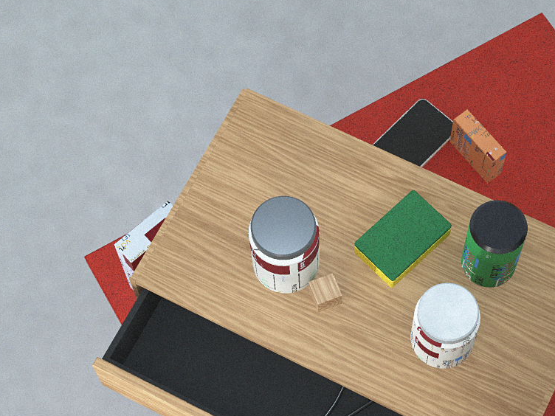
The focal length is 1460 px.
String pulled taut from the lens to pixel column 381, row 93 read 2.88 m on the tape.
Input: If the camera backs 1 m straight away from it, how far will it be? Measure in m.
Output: 3.88 m
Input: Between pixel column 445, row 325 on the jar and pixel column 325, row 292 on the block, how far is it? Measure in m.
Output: about 0.17 m
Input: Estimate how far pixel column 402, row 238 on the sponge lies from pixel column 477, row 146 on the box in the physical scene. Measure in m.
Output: about 0.38 m
